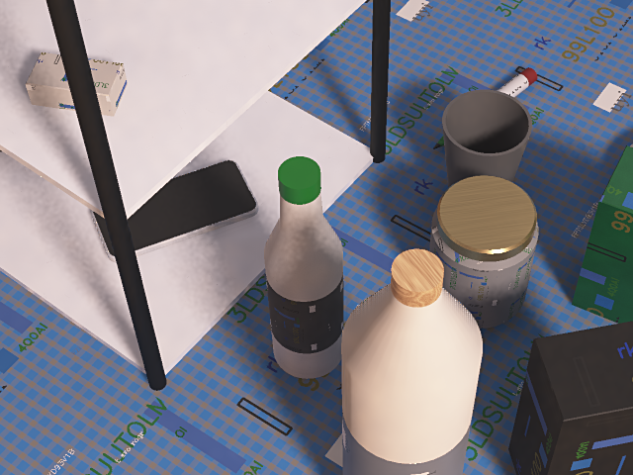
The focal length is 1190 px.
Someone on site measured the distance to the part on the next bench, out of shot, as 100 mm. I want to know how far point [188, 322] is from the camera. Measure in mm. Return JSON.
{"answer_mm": 1025}
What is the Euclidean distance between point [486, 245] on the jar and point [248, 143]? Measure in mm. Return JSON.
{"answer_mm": 303}
